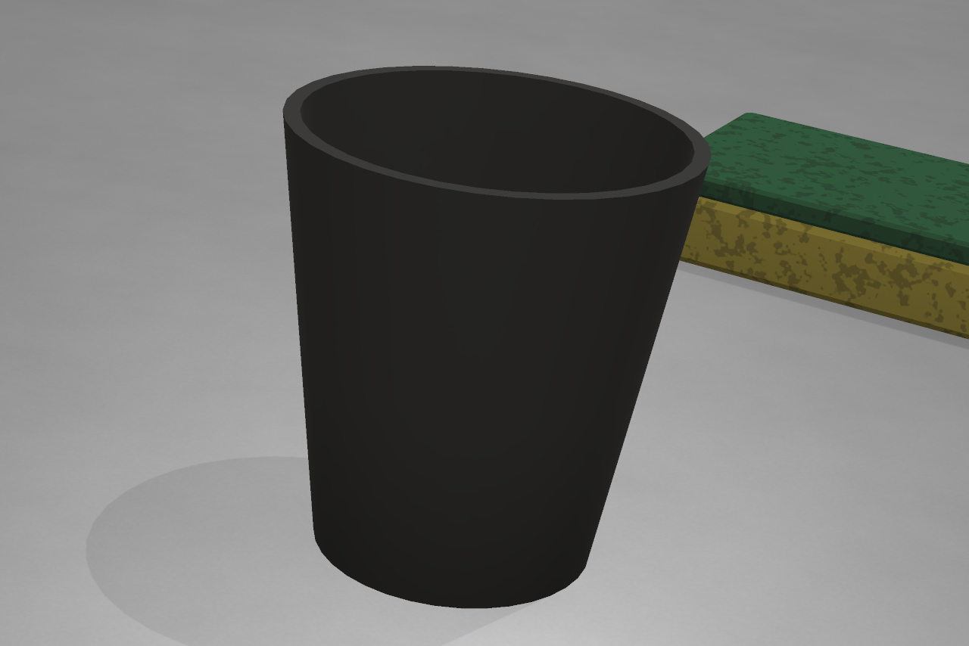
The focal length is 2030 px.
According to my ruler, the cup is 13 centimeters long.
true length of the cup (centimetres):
13
